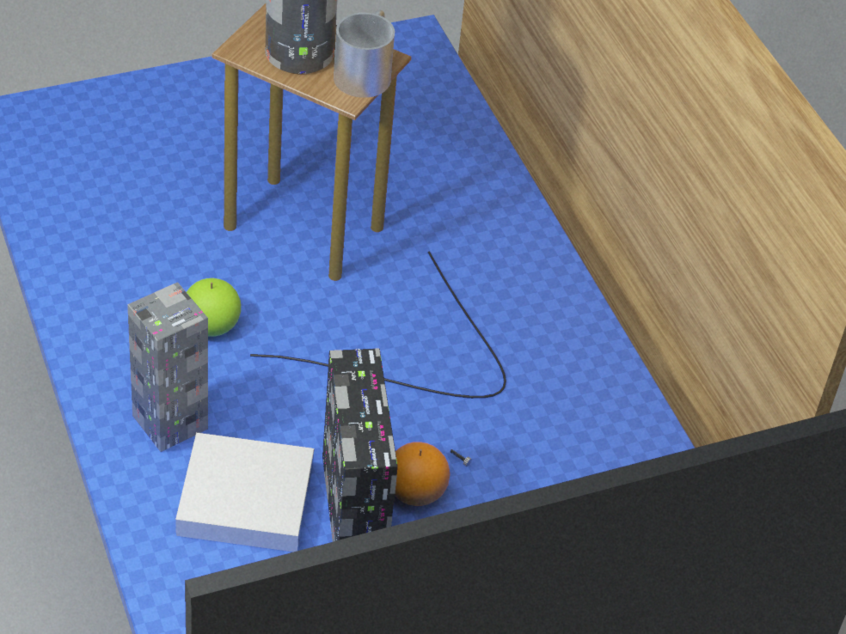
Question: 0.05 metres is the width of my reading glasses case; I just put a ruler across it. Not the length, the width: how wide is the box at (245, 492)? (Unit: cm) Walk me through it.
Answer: Depth ~ 234.5 cm
Edges: (184, 483), (306, 500)
Apparent span = sqrt((306 - 184)**2 + (500 - 483)**2) = 123 px
Focal length ~ 1950 px
Physical span = depth * apparent span / focal length = 234.5 * 123 / 1950 = 14.8 cm
